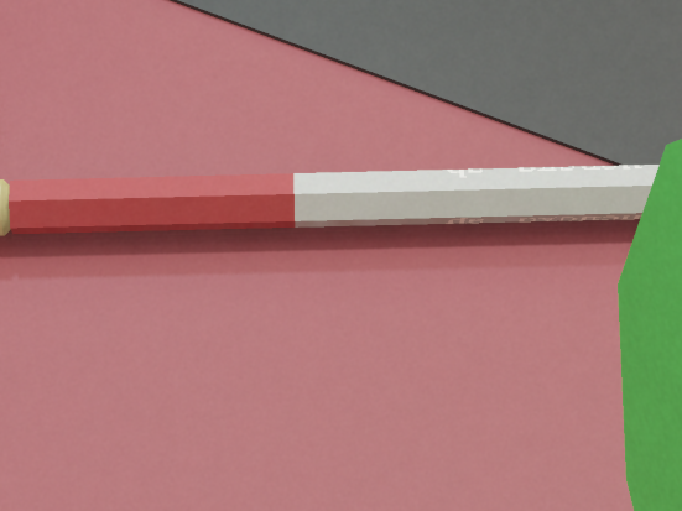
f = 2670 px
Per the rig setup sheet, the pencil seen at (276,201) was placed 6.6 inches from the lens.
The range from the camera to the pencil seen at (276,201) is 6.6 inches.
